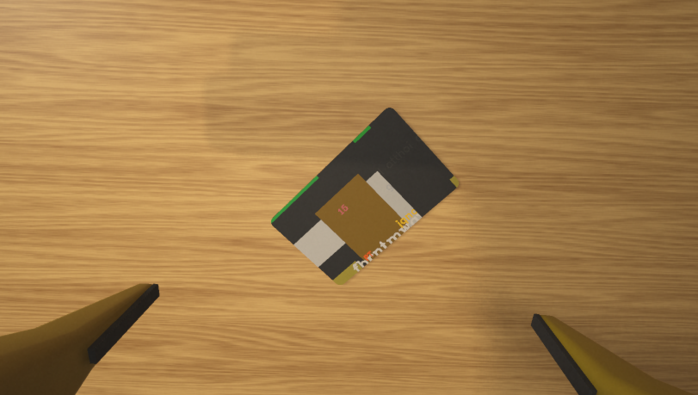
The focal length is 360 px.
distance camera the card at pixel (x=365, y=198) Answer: 18.7 centimetres
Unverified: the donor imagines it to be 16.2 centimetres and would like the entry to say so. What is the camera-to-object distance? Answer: 18.7 centimetres
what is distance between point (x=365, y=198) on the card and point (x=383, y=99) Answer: 5 centimetres
